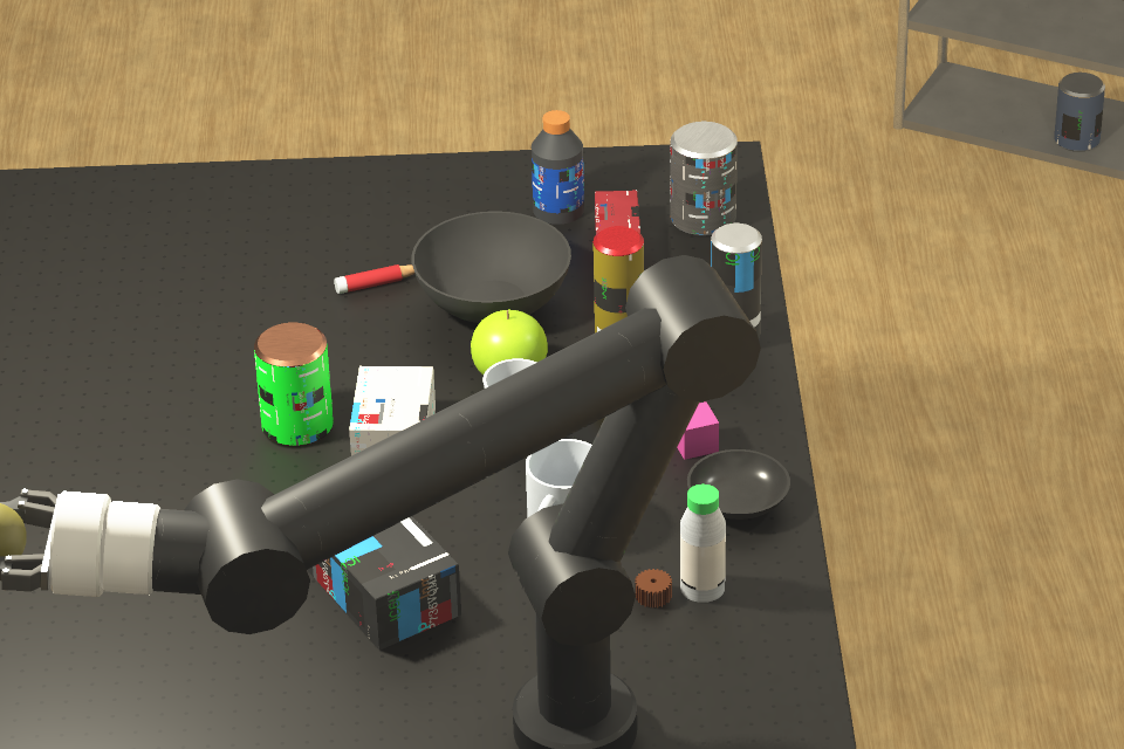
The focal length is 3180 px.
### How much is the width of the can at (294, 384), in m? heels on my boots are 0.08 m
0.07 m

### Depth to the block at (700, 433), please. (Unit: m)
3.23 m

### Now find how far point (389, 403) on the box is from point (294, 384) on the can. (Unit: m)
0.1 m

